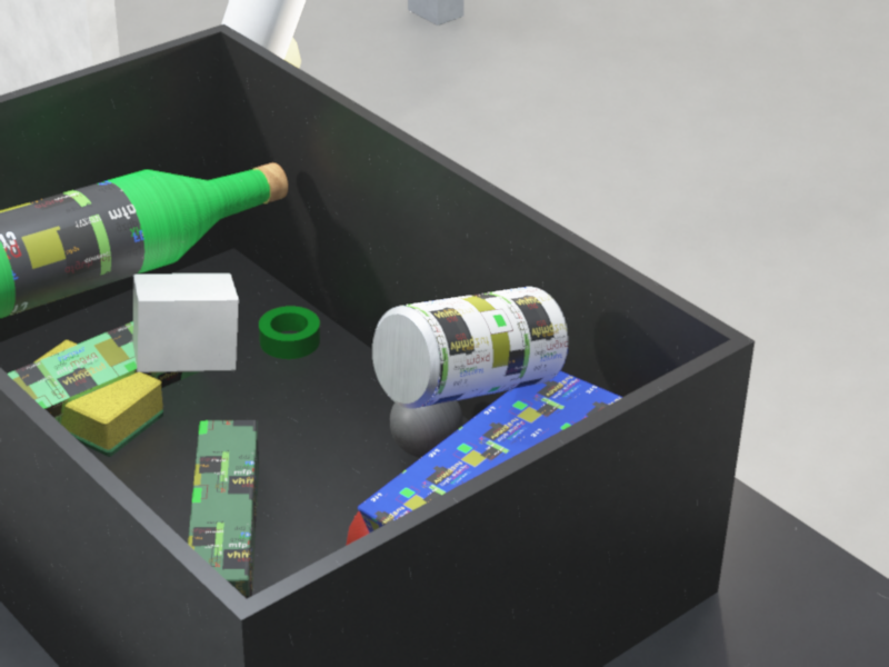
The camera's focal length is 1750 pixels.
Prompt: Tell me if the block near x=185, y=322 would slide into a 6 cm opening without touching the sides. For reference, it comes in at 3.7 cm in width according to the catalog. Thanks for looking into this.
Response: yep

